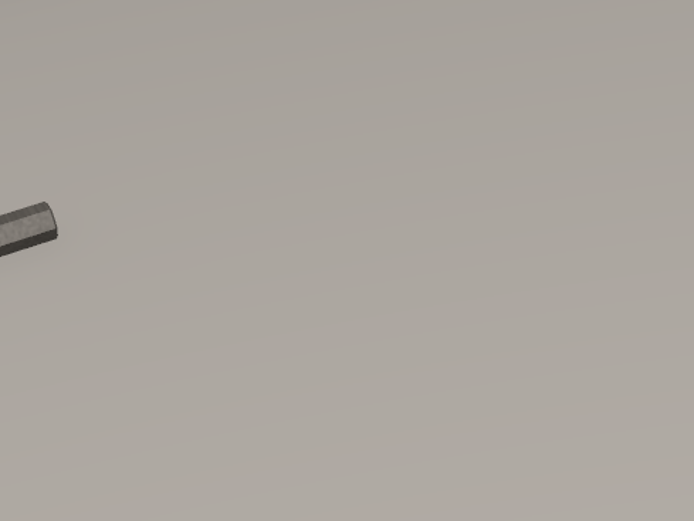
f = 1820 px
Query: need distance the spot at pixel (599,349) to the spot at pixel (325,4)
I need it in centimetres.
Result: 14.7 cm.
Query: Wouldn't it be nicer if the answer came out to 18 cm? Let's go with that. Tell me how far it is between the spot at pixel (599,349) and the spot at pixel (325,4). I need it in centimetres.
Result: 14.7 cm.
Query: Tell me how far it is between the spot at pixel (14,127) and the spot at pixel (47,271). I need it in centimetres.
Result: 6 cm.
